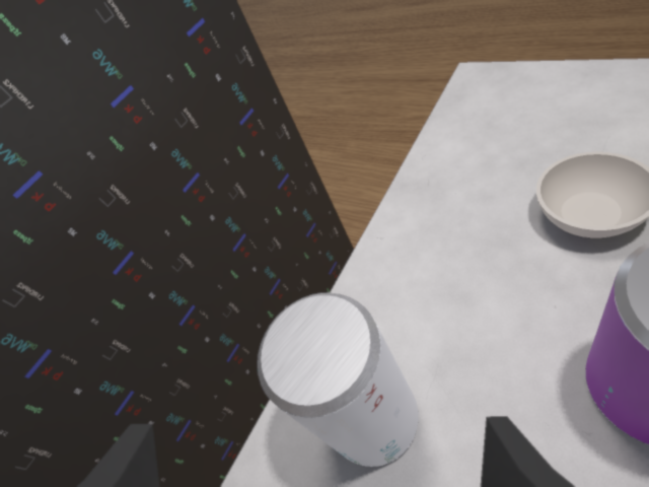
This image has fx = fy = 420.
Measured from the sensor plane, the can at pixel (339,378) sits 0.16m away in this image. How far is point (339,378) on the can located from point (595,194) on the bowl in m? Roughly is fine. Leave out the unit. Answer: 0.23
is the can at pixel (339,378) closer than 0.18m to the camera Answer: Yes
